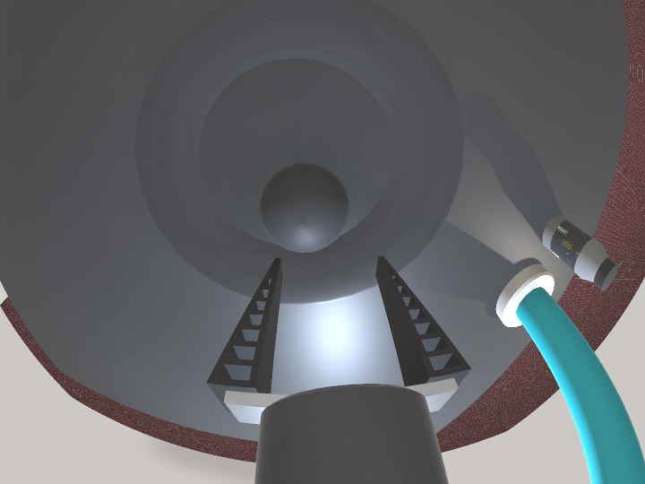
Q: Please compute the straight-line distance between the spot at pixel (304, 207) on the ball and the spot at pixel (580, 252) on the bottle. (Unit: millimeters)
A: 263 millimeters.
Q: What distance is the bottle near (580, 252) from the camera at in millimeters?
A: 153 millimeters.
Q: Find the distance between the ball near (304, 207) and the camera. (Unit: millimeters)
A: 129 millimeters.
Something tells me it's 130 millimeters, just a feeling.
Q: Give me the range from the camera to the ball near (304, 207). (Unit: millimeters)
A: 129 millimeters.
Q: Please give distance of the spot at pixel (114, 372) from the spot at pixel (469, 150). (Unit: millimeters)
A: 671 millimeters.
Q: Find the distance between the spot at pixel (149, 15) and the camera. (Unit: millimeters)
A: 106 millimeters.
